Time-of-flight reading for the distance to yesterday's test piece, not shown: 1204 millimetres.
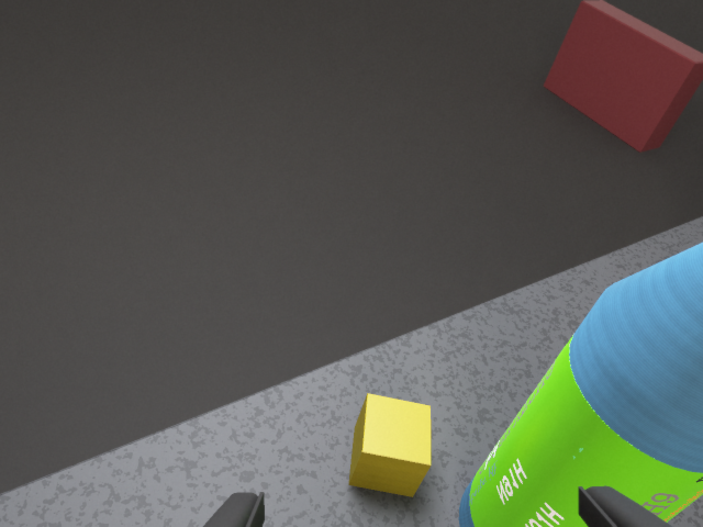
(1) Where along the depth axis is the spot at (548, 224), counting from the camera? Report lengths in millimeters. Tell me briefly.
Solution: Relative to the camera, the spot at (548, 224) sits at a depth of 1596 millimetres.
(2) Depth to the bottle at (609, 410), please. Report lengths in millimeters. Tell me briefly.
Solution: The bottle at (609, 410) has a depth from the camera of 173 millimetres.
